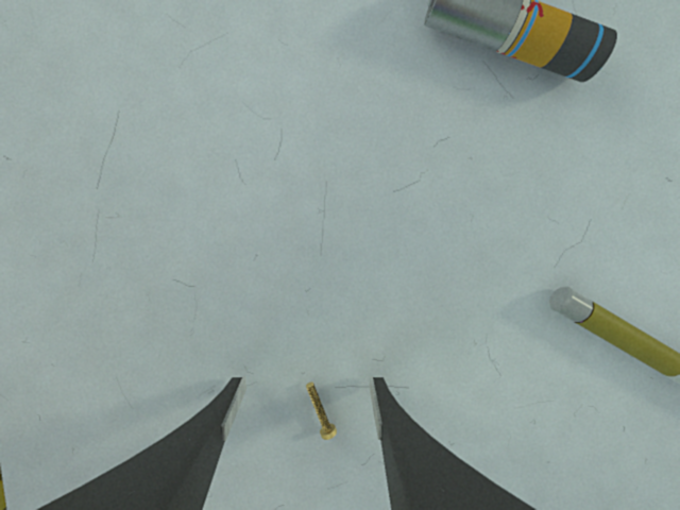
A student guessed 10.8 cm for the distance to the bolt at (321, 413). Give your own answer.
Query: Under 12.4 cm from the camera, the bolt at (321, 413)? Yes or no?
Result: No.
